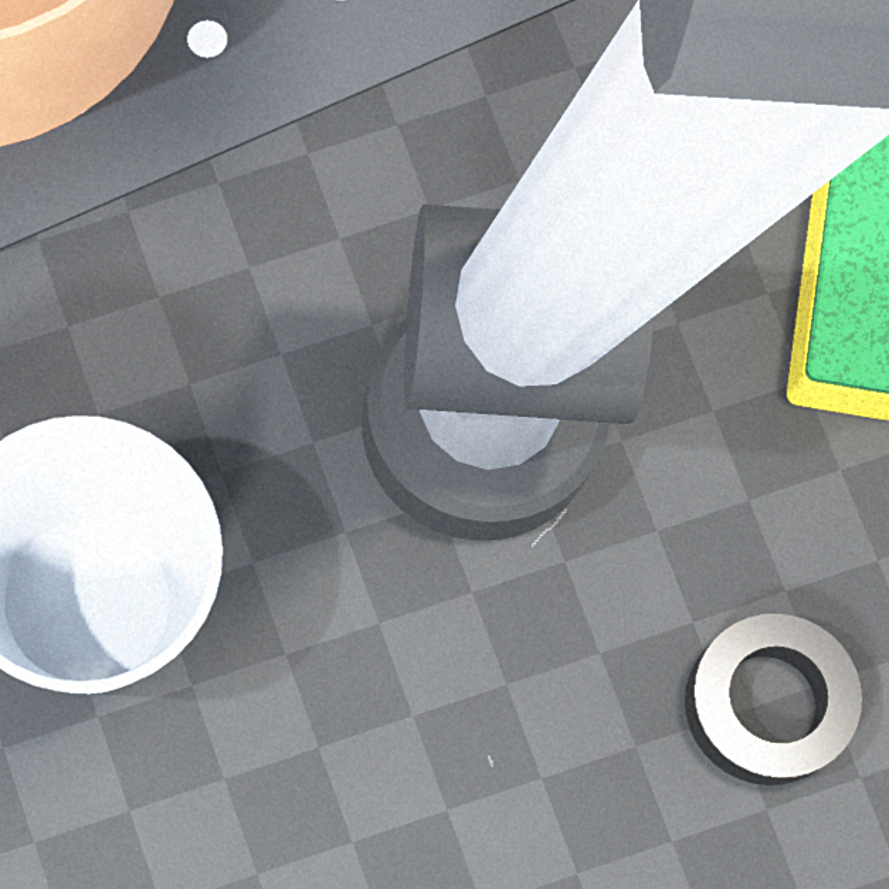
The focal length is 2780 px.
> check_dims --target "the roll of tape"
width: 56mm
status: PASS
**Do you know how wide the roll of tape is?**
56mm

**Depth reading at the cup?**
920mm

